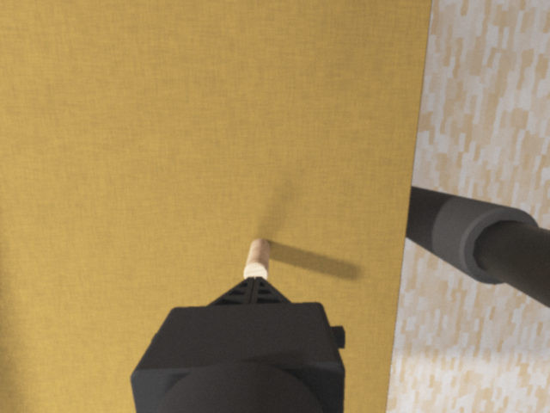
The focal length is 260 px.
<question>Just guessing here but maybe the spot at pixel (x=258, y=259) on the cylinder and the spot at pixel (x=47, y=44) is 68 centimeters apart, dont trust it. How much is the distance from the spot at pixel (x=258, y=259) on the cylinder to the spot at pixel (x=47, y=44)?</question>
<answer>30 centimeters</answer>
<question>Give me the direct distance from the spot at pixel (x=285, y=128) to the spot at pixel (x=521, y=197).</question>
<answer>126 centimeters</answer>
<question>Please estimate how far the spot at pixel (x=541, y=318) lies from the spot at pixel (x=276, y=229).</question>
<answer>154 centimeters</answer>
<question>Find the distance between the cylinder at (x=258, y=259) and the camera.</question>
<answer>24 centimeters</answer>
